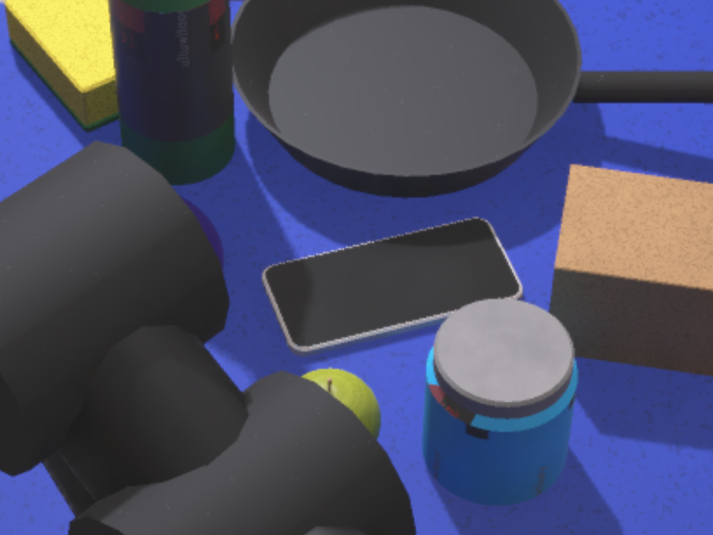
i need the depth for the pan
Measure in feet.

5 feet.

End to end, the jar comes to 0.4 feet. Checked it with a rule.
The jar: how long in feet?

0.4 feet.

